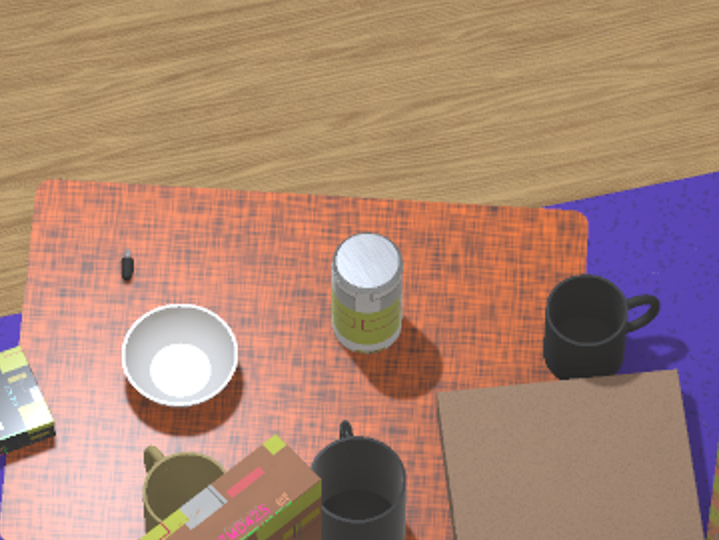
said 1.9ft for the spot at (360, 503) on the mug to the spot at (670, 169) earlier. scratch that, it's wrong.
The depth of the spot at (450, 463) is 17.1ft.
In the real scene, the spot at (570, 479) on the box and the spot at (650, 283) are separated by 0.8ft, point to point.
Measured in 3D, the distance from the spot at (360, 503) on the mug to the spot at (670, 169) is 3.4ft.
